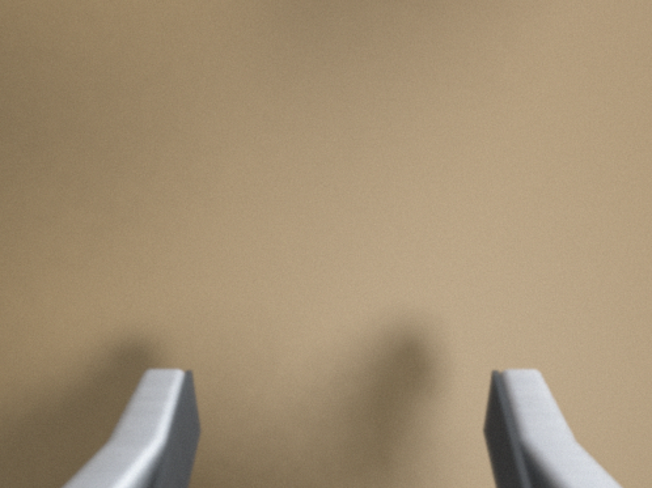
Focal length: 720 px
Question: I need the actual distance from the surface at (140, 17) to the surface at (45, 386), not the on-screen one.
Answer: Approximately 75 mm.

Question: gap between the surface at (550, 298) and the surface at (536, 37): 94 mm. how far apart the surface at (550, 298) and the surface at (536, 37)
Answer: That's given as 94 mm.

